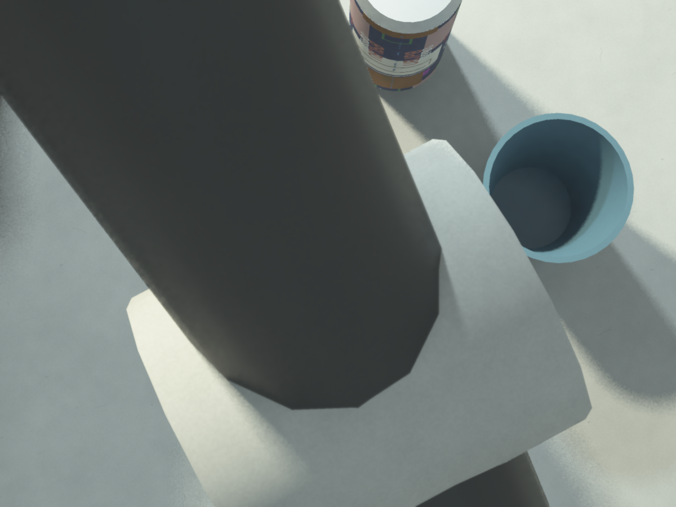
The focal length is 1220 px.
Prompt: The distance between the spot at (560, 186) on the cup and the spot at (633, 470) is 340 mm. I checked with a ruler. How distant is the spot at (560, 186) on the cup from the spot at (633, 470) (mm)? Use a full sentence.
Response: Taking depth into account, the spot at (560, 186) on the cup and the spot at (633, 470) are 340 mm apart.

